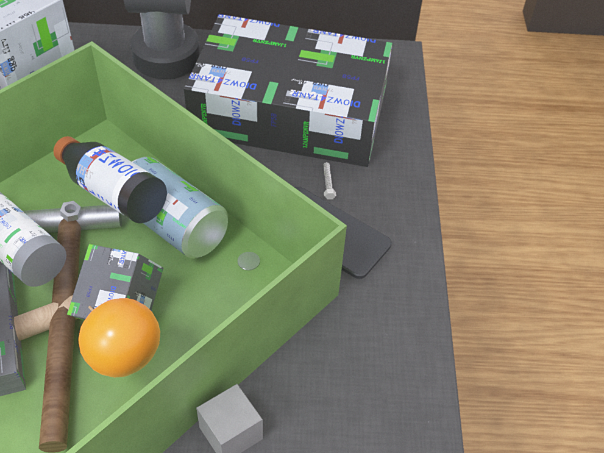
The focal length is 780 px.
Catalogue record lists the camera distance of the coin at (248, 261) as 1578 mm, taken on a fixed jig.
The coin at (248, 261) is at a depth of 1578 mm.
